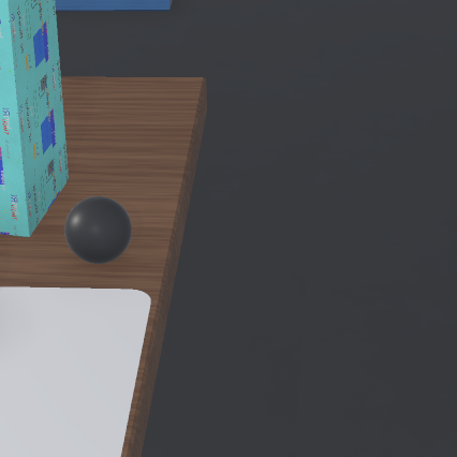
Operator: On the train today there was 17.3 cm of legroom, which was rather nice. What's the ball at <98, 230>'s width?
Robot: Roughly 3.9 cm.
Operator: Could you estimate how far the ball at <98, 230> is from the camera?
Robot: Estimated at 101.1 cm.
